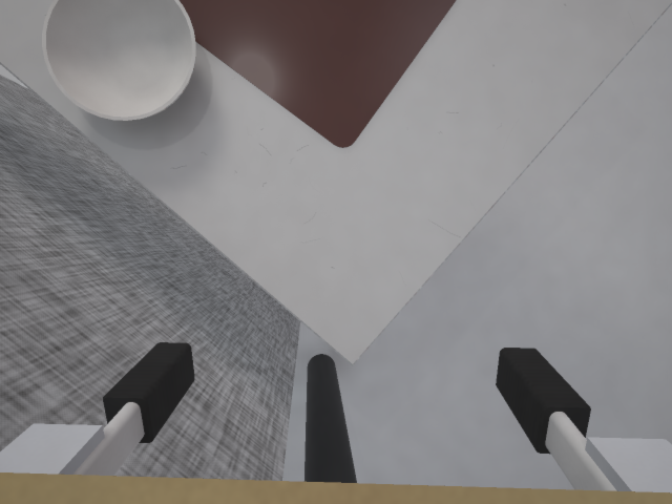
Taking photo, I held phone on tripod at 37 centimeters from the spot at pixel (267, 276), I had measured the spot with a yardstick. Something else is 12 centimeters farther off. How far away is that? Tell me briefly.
It works out to 49 centimeters.

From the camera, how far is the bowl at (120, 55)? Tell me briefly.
Depth: 34.6 centimeters.

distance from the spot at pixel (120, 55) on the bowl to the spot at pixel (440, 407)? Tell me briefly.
Straight line: 125.2 centimeters.

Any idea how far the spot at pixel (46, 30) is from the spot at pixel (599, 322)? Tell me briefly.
I get 152.7 centimeters.

